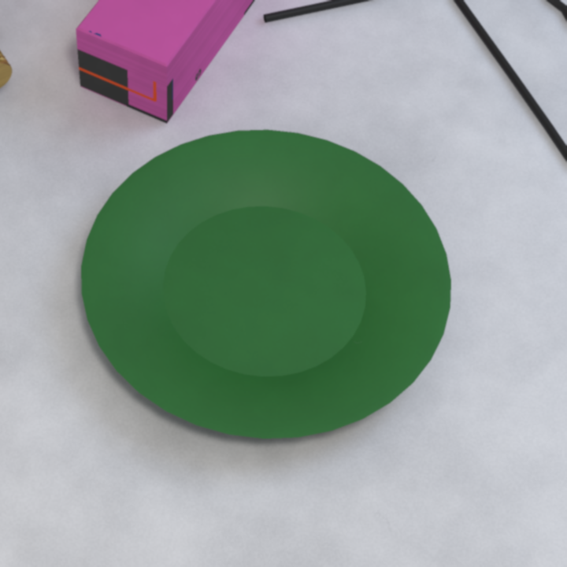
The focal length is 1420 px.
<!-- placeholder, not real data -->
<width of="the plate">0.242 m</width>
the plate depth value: 0.562 m
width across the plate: 0.143 m
